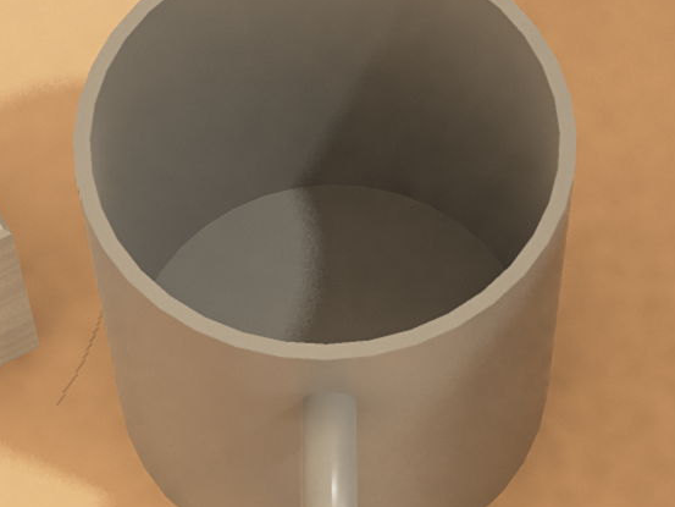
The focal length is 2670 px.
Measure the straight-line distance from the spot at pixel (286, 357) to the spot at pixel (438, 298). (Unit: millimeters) About 110 mm apart.
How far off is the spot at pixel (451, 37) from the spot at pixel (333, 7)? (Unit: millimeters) That's roughly 24 mm.
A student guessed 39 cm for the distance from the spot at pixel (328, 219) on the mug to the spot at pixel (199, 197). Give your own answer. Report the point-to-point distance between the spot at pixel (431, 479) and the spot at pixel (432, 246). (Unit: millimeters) Around 73 mm, point to point.
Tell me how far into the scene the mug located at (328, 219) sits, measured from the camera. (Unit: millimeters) It's 574 mm away.
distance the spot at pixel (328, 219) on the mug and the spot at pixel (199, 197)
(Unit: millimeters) About 30 mm, straight-line.
